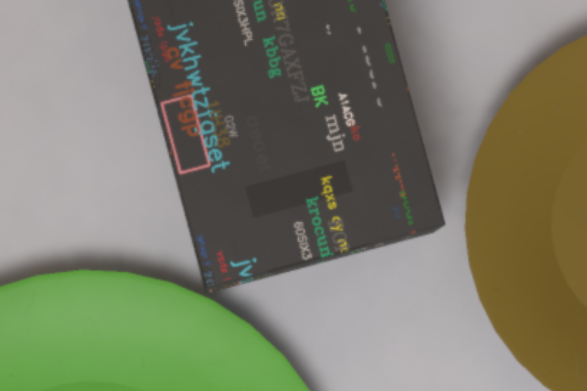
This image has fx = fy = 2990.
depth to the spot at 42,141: 123.1 cm
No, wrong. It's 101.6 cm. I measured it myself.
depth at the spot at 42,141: 101.6 cm
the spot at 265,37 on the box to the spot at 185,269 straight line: 9.5 cm
